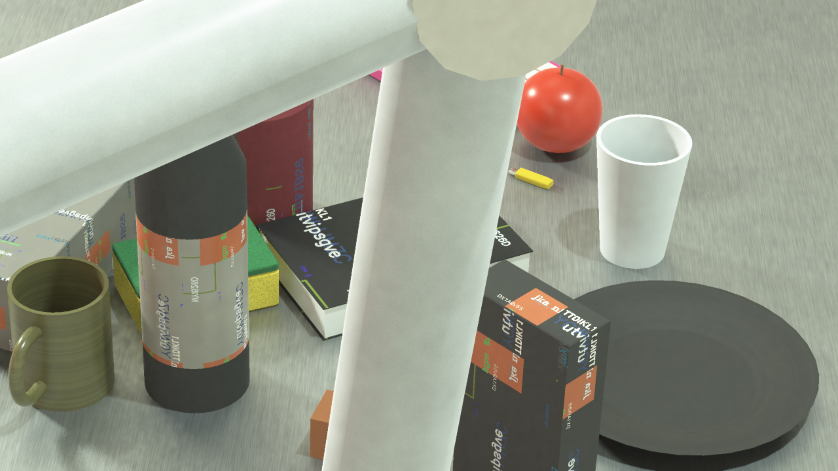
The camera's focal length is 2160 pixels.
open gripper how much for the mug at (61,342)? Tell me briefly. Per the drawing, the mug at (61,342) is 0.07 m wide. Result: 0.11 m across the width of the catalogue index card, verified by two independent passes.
0.07 m wide.
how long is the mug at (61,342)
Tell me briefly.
It's 0.11 m long.
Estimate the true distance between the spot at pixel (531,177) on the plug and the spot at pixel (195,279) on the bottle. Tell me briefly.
Straight line: 0.42 m.
